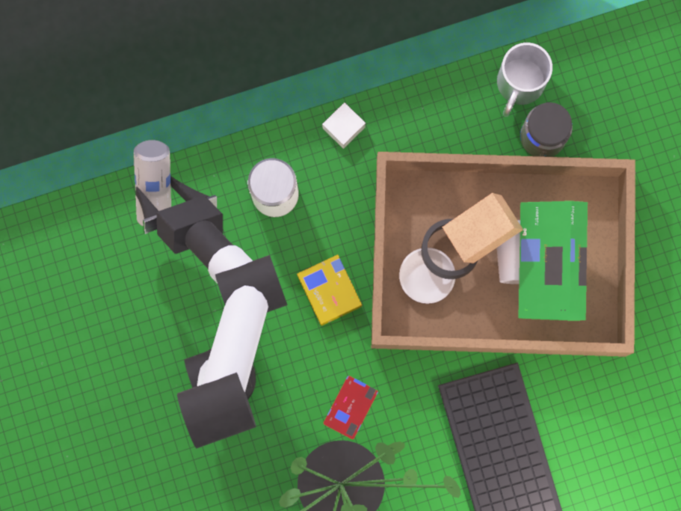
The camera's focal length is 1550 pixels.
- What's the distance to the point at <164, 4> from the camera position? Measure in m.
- 2.61 metres
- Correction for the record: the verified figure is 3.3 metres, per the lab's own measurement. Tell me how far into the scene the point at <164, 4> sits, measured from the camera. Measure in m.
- 3.3 metres
